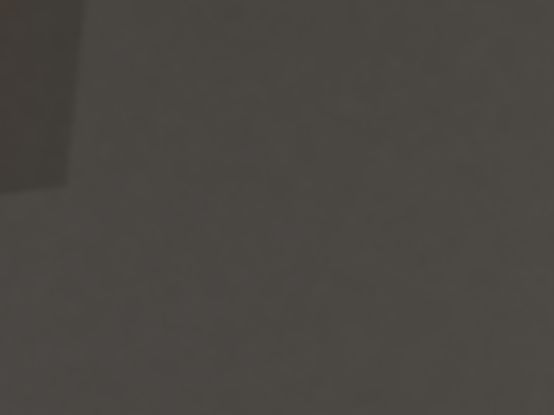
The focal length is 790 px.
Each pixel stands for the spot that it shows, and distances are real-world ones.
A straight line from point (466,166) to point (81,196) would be 0.1 m long.
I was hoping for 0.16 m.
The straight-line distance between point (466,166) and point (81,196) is 0.1 m.
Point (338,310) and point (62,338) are 0.07 m apart.
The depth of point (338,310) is 0.2 m.
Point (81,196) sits 0.2 m from the camera.
